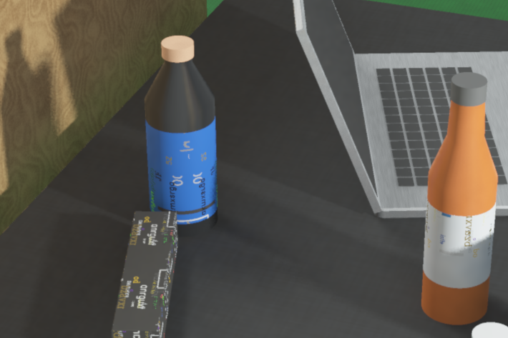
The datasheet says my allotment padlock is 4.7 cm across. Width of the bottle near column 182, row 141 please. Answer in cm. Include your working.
Depth ≈ 147.1 cm
Endpoints: (146, 137), (214, 134)
Span in the image = √((214 - 146)² + (137 - 134)²) = 68 px
Focal length ≈ 1550 px
Physical span = depth × span in the image / focal length = 147.1 × 68 / 1550 = 6.5 cm
